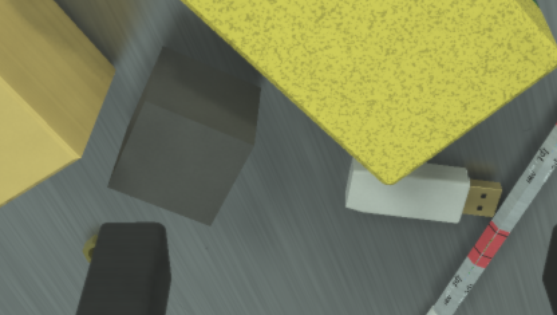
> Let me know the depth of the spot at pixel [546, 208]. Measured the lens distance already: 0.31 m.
0.31 m
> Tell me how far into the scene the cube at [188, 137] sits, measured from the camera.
0.259 m
